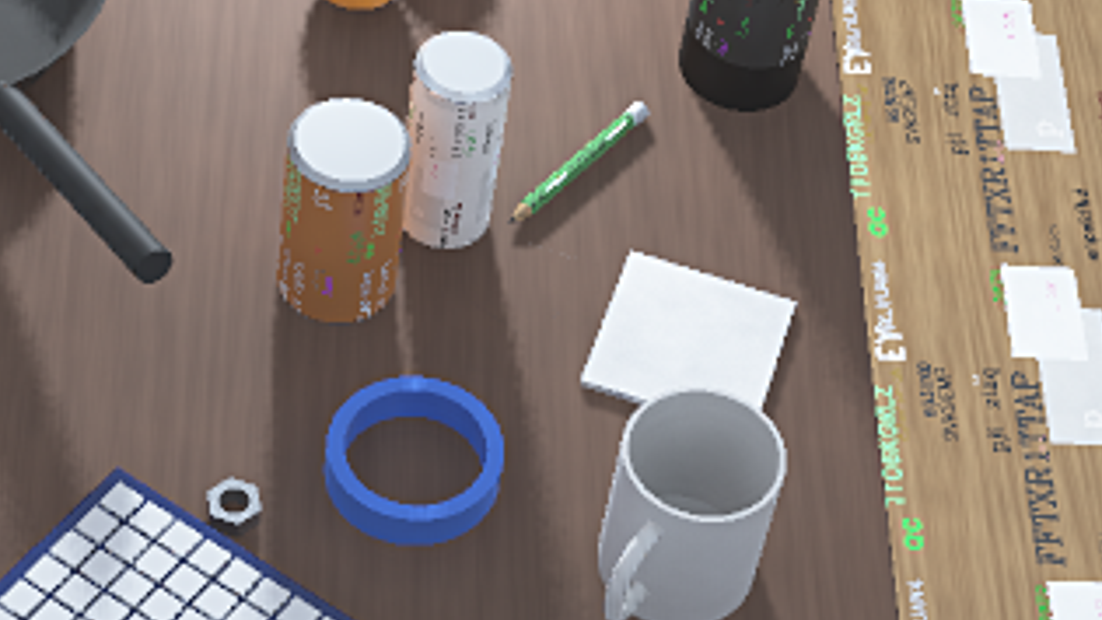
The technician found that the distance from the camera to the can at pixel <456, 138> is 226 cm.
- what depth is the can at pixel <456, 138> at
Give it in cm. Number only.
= 226
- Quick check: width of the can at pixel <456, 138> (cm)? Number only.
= 7
